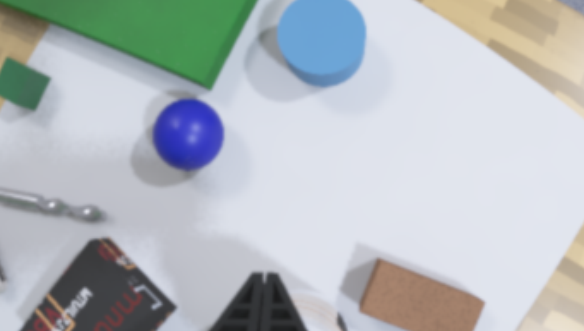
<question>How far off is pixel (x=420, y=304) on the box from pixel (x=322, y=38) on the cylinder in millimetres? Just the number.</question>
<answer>147</answer>
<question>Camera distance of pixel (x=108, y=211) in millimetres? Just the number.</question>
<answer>309</answer>
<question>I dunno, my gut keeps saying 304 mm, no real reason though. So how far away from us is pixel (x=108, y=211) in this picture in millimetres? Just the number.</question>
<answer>309</answer>
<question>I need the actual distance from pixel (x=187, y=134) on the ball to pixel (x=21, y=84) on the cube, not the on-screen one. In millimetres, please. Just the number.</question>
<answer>122</answer>
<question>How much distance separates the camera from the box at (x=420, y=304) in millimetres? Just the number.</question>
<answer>263</answer>
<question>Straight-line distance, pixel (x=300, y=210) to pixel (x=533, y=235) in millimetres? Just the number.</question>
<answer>136</answer>
